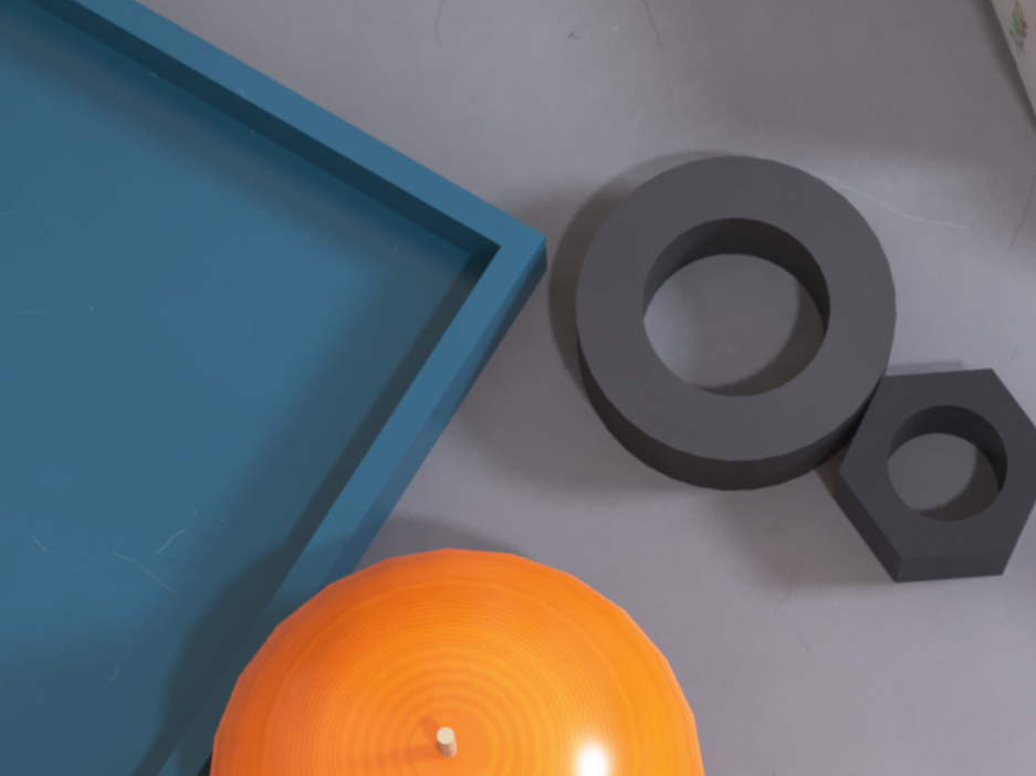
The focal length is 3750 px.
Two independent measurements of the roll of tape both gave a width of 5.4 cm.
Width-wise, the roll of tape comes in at 5.4 cm.
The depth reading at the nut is 64.1 cm.
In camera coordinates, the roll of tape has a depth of 64.7 cm.
